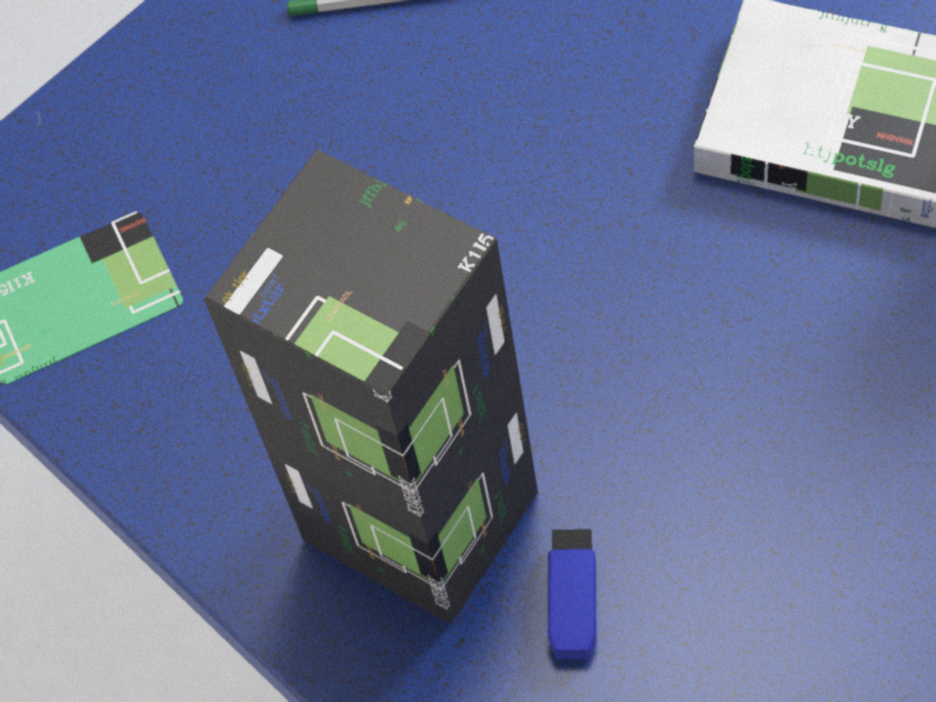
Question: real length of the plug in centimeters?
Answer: Approx. 5.2 cm.

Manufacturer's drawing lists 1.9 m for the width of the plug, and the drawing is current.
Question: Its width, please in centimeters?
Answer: Roughly 1.9 cm. The 1.9 m figure must have the wrong number or unit.

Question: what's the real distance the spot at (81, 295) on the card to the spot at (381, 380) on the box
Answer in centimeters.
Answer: Approx. 30.4 cm.

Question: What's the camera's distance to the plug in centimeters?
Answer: Approx. 87.3 cm.

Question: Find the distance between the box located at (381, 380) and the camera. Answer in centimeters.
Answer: Approx. 70.8 cm.

